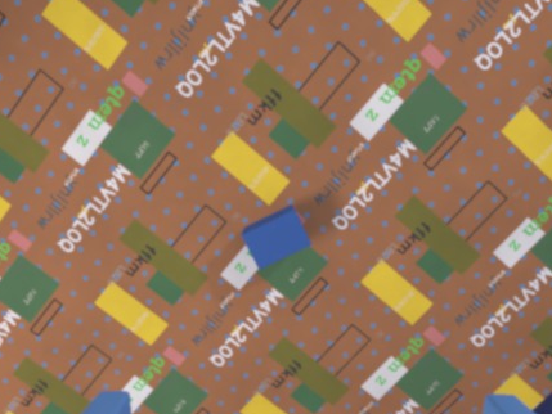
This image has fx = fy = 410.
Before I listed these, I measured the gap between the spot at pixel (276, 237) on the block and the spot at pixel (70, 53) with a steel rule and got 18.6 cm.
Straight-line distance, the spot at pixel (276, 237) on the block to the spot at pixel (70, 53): 18.6 cm.
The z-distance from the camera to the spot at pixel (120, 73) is 28.2 cm.
